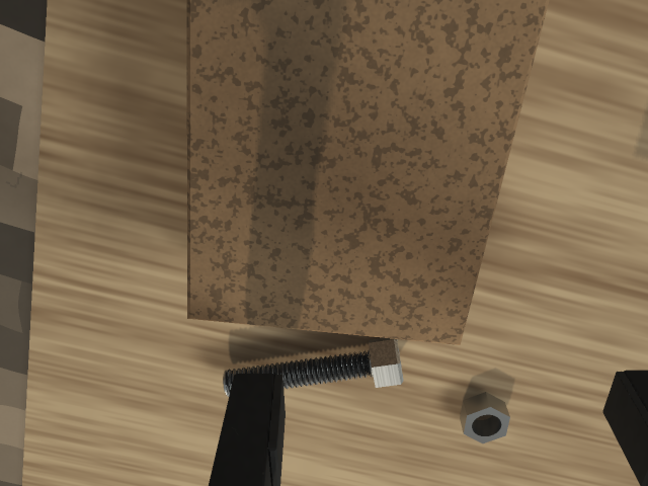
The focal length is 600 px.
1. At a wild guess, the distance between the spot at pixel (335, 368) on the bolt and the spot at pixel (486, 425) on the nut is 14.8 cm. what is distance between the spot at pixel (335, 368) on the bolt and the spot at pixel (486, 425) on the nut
5.4 cm.
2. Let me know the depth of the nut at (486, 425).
18.5 cm.
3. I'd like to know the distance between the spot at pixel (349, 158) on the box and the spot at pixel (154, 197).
6 cm.
